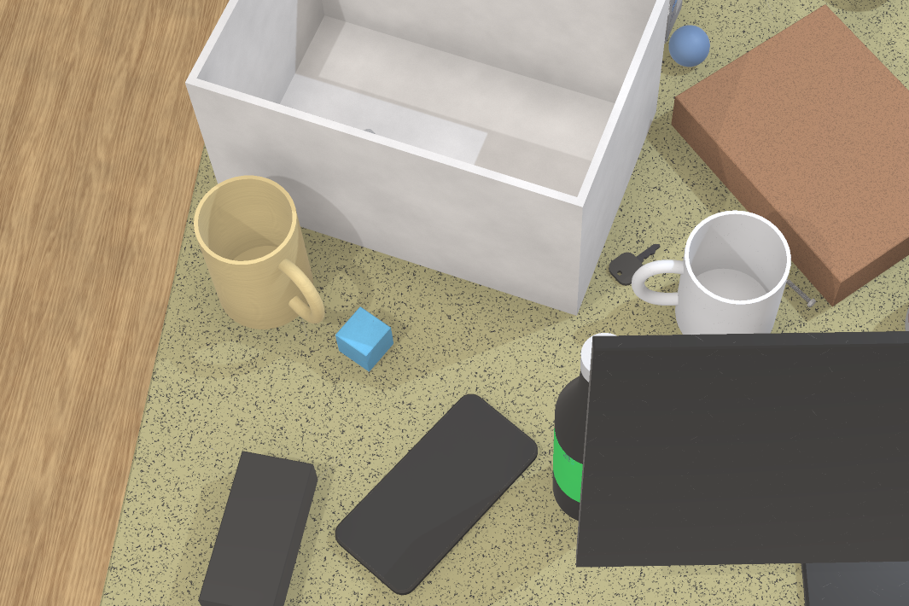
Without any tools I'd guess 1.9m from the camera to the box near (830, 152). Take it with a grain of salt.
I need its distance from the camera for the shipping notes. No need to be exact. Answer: Roughly 1.3m
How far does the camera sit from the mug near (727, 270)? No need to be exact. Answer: Roughly 1.3m
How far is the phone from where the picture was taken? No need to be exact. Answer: Roughly 1.2m
